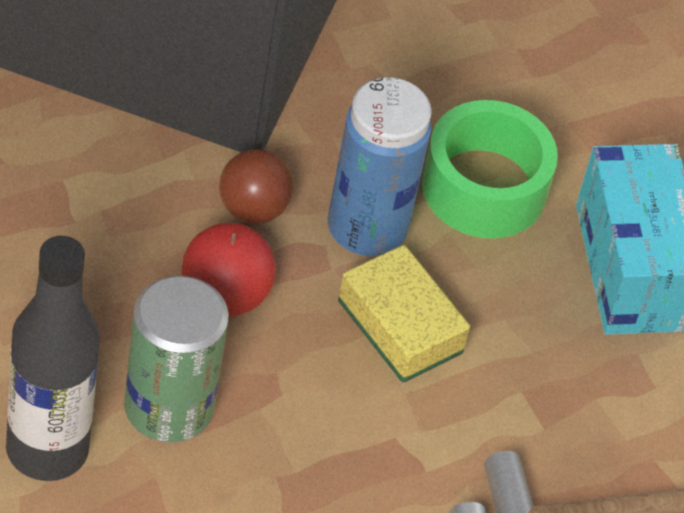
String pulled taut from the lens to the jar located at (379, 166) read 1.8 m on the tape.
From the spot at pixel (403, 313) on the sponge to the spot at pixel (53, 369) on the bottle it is 0.25 m.
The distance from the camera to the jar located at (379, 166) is 1.8 m.
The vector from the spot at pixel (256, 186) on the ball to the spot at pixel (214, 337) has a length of 0.17 m.
